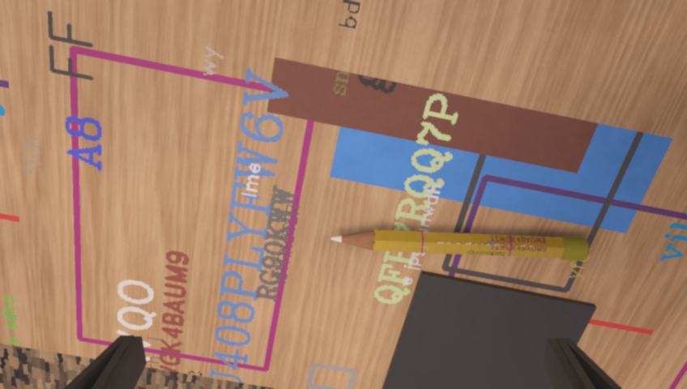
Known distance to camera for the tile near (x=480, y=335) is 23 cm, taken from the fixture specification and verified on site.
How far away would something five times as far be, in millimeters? 1150 mm.
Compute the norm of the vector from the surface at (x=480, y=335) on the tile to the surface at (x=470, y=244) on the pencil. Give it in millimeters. 50 mm.
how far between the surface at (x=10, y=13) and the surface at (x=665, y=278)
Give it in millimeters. 261 mm.
